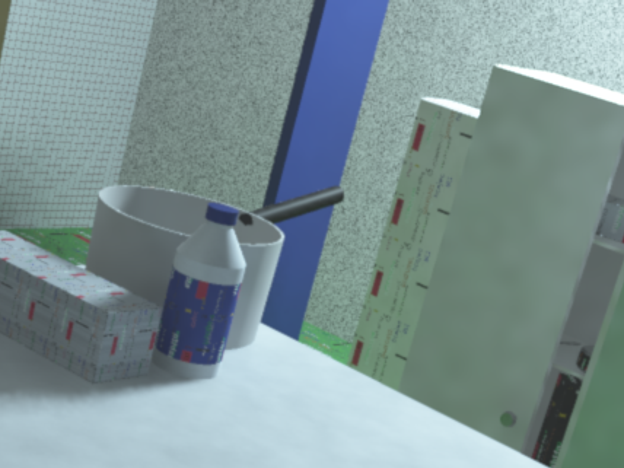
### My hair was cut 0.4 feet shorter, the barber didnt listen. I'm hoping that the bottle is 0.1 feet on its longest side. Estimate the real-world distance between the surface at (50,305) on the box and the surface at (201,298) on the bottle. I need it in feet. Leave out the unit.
0.5

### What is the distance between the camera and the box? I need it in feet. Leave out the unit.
4.1

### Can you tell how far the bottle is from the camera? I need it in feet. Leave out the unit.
4.2

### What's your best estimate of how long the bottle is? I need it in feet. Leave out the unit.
0.5

